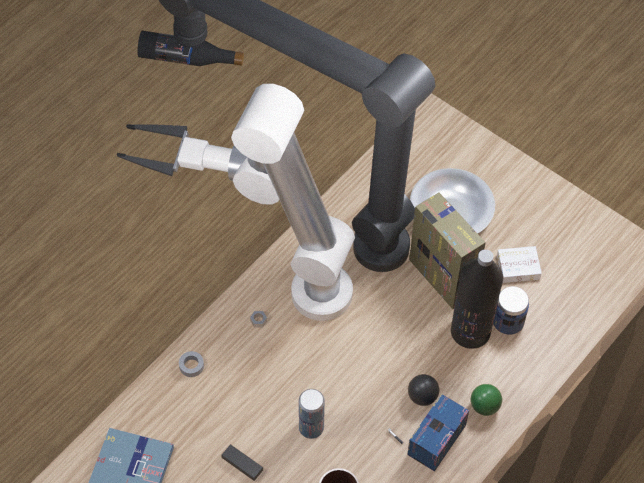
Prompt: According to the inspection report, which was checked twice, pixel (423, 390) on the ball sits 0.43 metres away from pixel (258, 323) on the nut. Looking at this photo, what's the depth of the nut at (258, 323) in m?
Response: 3.39 metres.

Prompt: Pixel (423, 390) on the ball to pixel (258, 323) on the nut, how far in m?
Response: 0.43 metres.

